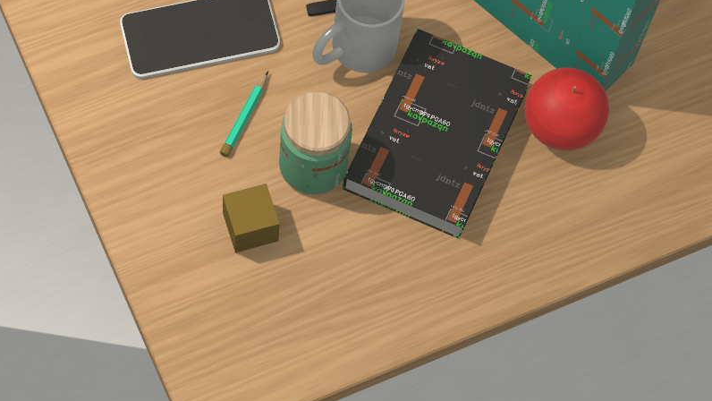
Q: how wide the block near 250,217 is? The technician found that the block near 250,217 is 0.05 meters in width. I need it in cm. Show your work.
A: Physical size = 5.0 cm (your figure)
There's nothing to calculate: the width is 5.0 cm.
